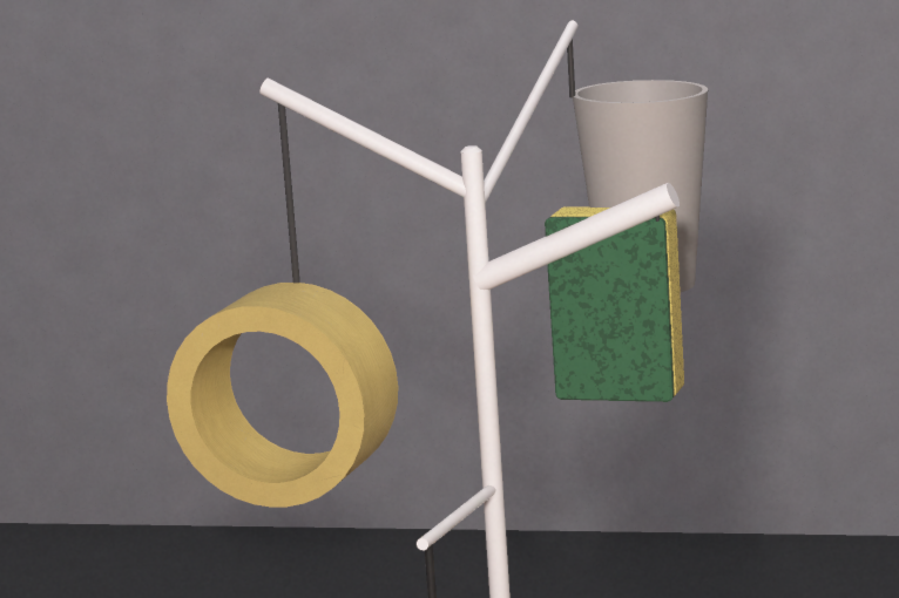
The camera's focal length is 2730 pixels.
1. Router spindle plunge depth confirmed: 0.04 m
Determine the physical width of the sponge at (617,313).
0.06 m
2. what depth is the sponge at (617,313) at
1.31 m
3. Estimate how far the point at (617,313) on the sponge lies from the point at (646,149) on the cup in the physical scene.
0.17 m
